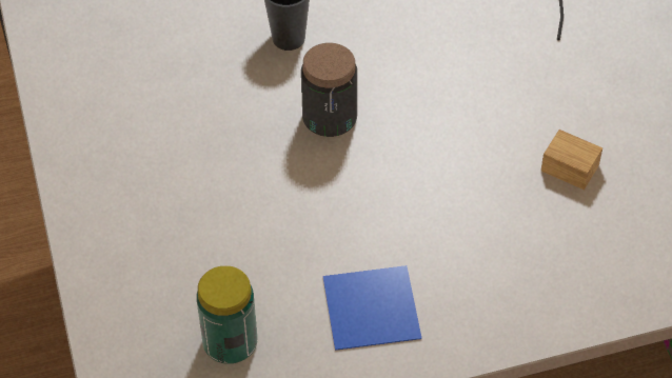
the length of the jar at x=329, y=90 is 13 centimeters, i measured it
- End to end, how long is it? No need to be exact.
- 13 centimeters
